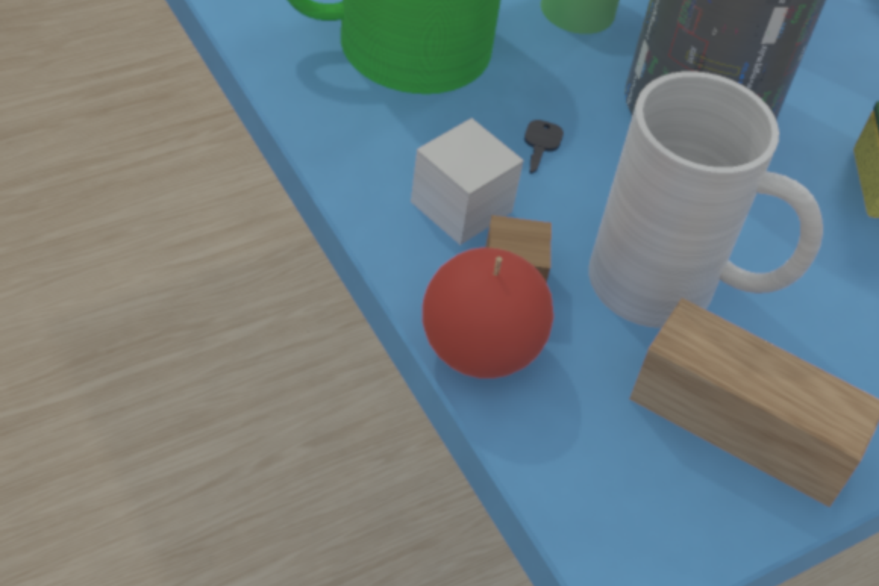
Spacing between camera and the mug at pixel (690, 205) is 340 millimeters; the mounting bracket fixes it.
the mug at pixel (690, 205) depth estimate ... 340 millimeters
